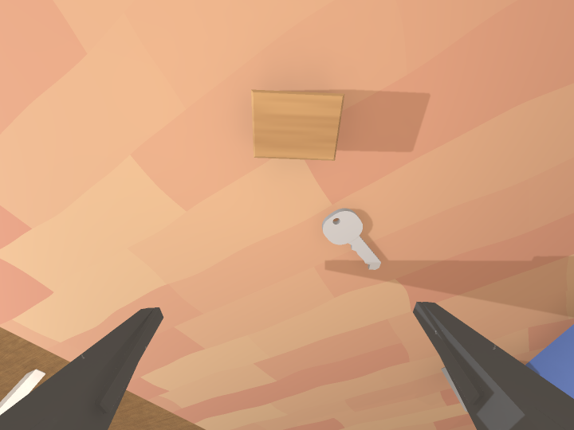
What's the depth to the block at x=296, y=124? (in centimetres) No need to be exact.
8 centimeters
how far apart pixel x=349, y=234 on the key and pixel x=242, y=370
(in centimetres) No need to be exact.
17 centimeters
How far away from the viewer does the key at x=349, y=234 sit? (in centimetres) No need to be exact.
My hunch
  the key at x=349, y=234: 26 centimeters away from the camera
12 centimeters
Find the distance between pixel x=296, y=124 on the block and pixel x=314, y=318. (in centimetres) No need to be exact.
14 centimeters
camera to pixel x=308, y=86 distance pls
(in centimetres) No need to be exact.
9 centimeters
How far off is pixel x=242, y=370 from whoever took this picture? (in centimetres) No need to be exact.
20 centimeters
